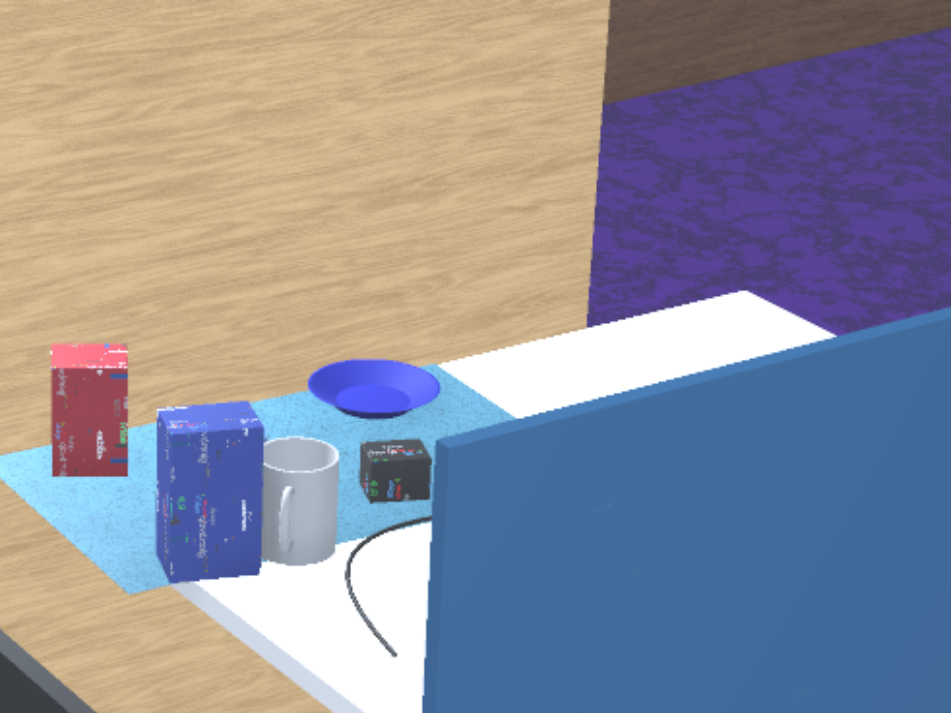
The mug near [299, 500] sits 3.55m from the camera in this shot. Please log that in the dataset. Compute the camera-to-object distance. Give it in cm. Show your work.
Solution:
Depth ≈ 355.0 cm, as given
No estimate is needed, so the answer is 355.0 cm.
